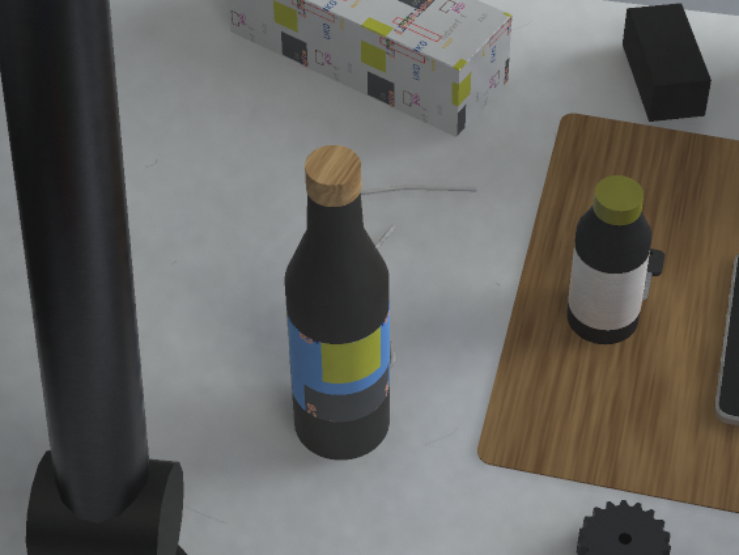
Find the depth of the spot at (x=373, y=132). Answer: About 1310 mm
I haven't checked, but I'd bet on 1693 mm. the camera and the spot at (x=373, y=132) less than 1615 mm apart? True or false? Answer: True
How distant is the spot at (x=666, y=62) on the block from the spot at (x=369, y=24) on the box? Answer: About 217 mm
